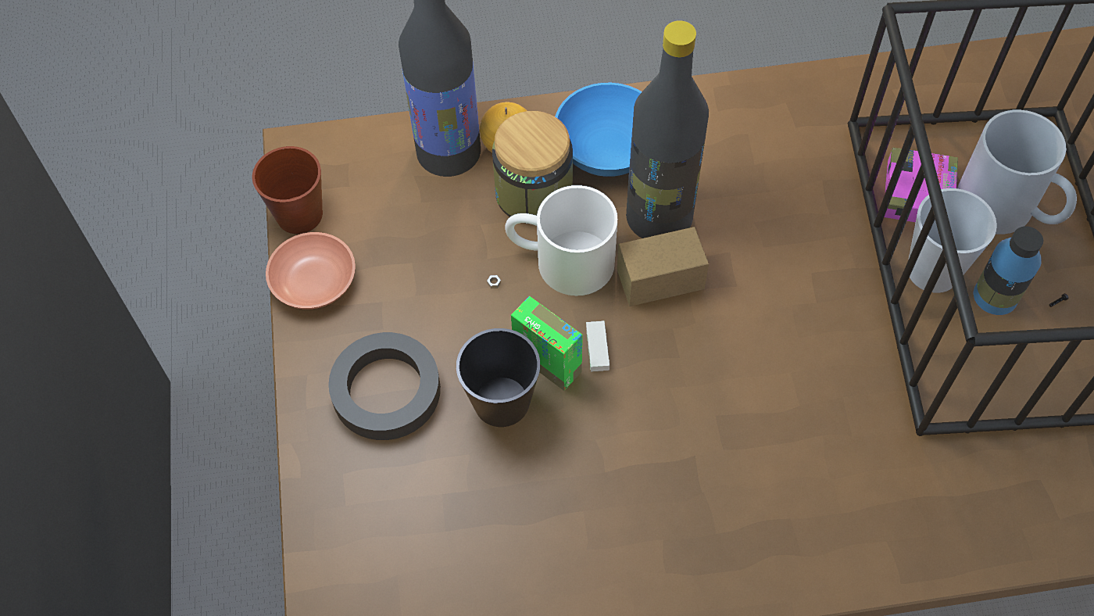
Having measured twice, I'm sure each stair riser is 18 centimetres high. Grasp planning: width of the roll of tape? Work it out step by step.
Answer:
Depth ≈ 132.5 cm
Edge pixels: (333, 403), (437, 368)
Size in the image = √((437 − 333)² + (403 − 368)²) = 110 px
Focal length ≈ 1280 px
Physical size = depth × size in the image ÷ focal length = 132.5 × 110 ÷ 1280 = 11.4 cm
